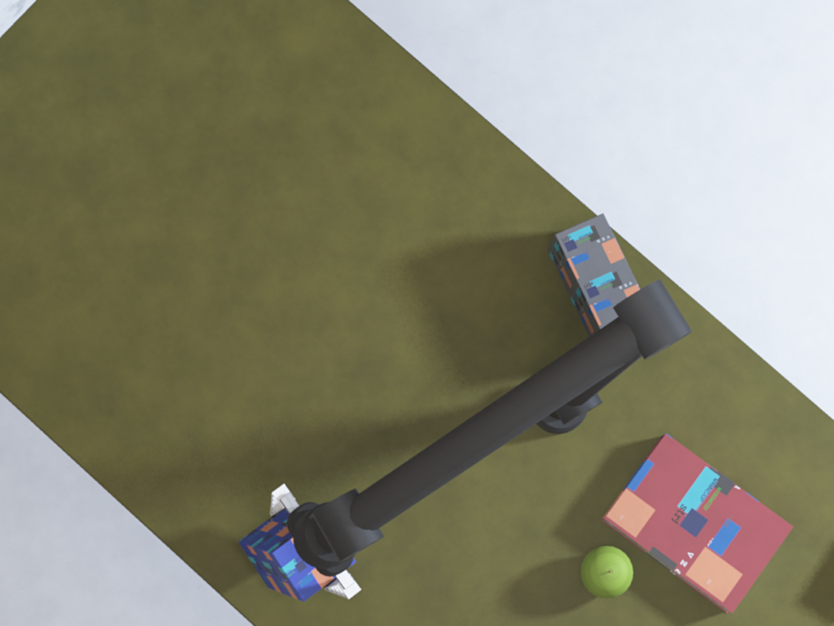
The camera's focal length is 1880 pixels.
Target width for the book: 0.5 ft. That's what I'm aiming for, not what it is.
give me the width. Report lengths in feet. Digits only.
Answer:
0.4
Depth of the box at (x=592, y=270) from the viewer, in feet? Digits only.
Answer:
7.3
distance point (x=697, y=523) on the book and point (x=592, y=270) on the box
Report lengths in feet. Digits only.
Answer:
1.1
